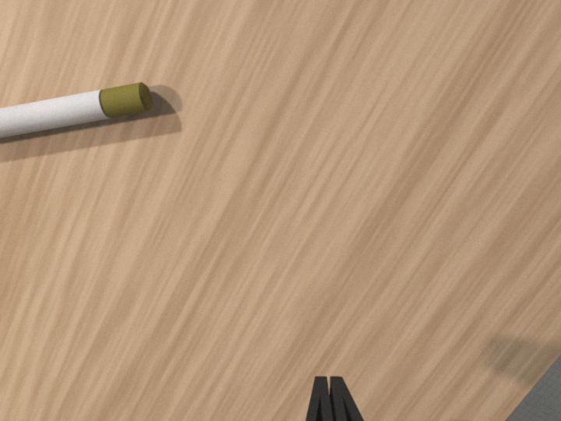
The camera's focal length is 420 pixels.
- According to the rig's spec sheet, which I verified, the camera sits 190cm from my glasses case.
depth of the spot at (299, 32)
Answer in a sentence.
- Measured from the camera, the spot at (299, 32) is 13.8cm away.
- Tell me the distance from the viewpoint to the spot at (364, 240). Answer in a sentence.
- Relative to the camera, the spot at (364, 240) sits at a depth of 15.6cm.
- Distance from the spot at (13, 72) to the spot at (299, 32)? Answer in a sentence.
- The spot at (299, 32) and the spot at (13, 72) are 9.9cm apart.
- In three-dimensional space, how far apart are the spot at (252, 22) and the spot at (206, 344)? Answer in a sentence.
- Between the spot at (252, 22) and the spot at (206, 344), the distance is 12.2cm.
